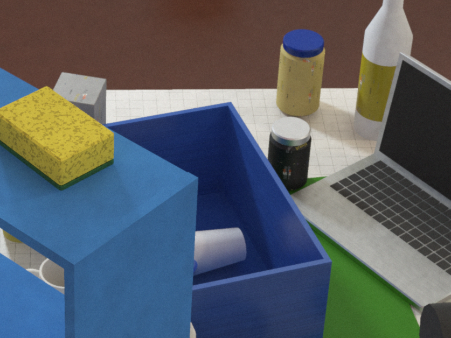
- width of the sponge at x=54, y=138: 0.08 meters
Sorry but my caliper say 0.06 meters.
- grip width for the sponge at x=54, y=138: 0.06 meters
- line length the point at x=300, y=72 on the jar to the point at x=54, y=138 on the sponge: 0.81 meters
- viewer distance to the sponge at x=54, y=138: 1.17 meters
